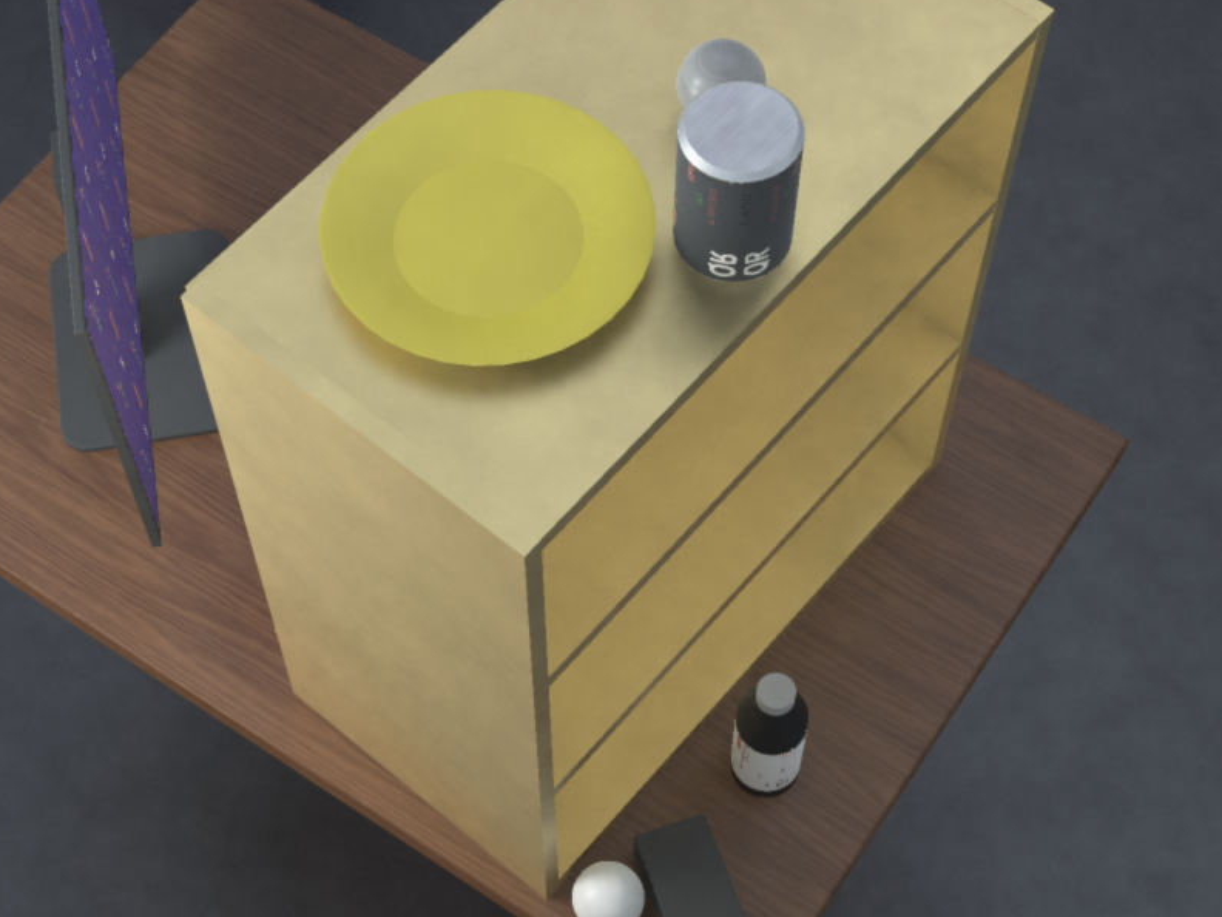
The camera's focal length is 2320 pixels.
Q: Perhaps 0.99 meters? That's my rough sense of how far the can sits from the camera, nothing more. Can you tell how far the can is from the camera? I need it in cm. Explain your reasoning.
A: Real size ≈ 7.1 cm
Opposite edges: (676, 177), (797, 185)
Size in pixels = √((797 - 676)² + (185 - 177)²) = 121 px
Distance from the camera = focal length × real size / size in pixels = 2320 × 7.1 / 121 = 136.1 cm
